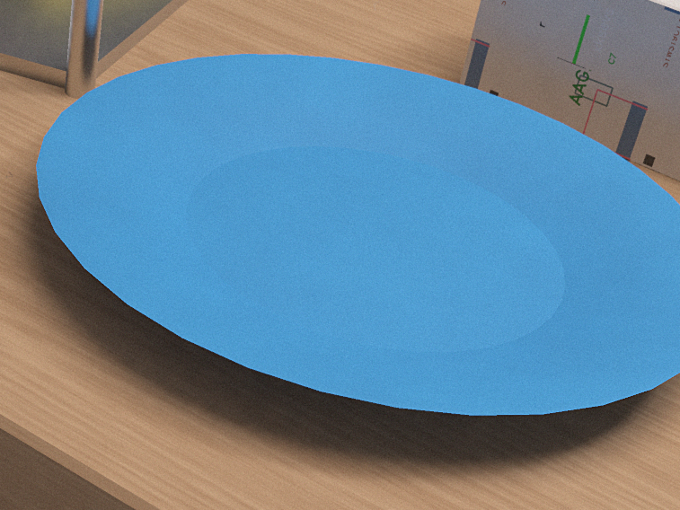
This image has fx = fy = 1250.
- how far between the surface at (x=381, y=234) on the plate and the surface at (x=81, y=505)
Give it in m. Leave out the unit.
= 0.15
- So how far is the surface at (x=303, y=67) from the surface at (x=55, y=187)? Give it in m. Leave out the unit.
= 0.14
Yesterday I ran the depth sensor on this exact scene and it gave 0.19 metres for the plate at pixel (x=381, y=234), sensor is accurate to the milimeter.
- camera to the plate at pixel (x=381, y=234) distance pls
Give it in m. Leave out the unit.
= 0.19
